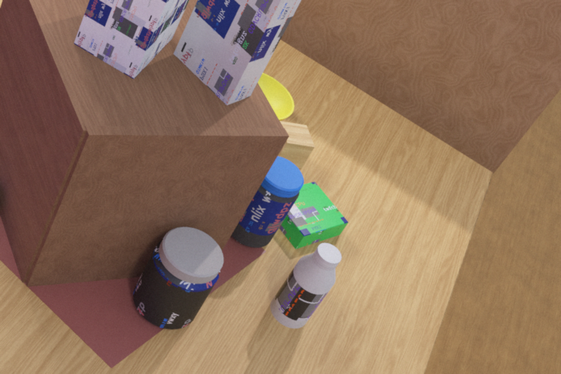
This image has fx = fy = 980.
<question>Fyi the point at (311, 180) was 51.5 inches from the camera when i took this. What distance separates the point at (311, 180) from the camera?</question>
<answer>The answer is 51.5 inches.</answer>
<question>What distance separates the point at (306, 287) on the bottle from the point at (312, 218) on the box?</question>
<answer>6.6 inches</answer>
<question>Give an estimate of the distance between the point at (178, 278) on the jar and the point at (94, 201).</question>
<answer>Straight line: 4.5 inches.</answer>
